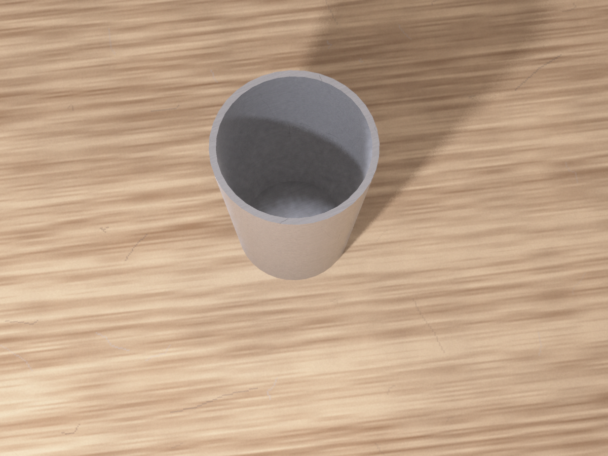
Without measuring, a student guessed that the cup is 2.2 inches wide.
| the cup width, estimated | 2.8 inches |
